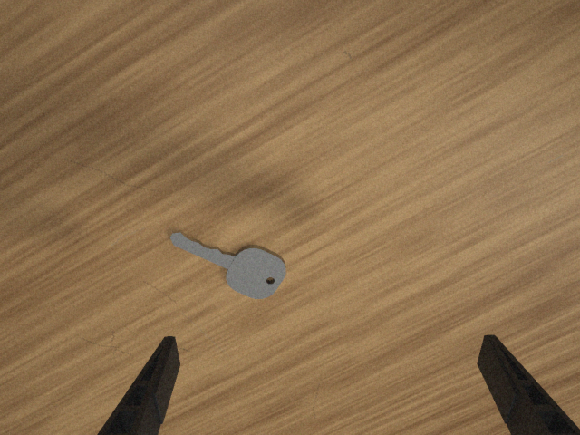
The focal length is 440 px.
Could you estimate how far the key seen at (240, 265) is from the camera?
It's roughly 206 millimeters from the lens.
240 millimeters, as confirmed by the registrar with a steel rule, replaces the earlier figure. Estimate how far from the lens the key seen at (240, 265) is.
You said it's 240 millimeters.
